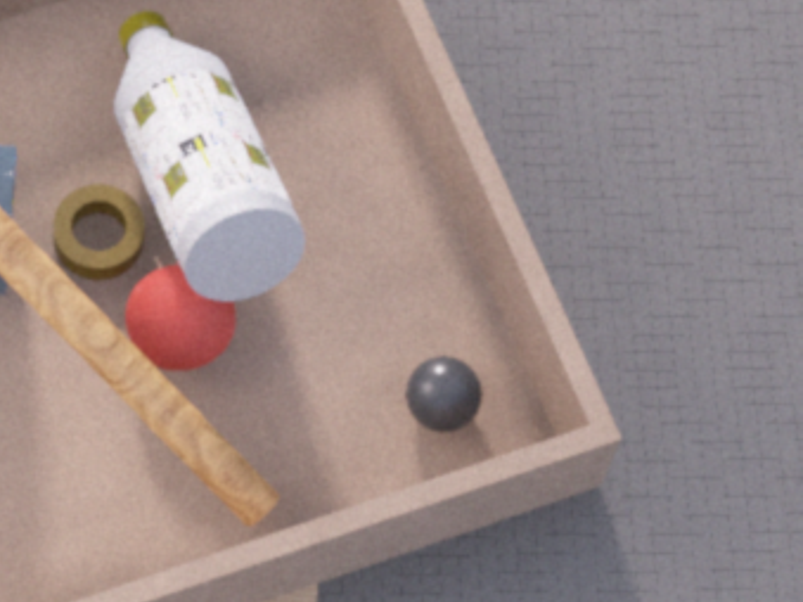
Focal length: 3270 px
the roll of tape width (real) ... 0.05 m
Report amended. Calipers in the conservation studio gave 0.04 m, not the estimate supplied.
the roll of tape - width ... 0.04 m
